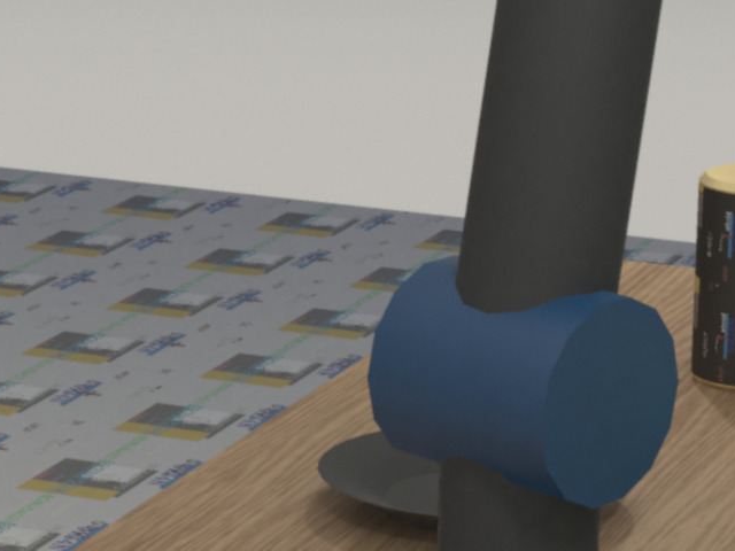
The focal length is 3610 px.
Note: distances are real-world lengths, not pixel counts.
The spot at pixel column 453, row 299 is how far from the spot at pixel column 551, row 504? Going straight from the spot at pixel column 551, row 504 to the spot at pixel column 453, row 299 covers 0.1m.
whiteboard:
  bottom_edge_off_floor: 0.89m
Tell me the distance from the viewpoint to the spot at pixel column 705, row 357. The depth of the spot at pixel column 705, row 357 is 2.06m.
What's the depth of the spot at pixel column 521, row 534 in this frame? The depth at the spot at pixel column 521, row 534 is 1.51m.
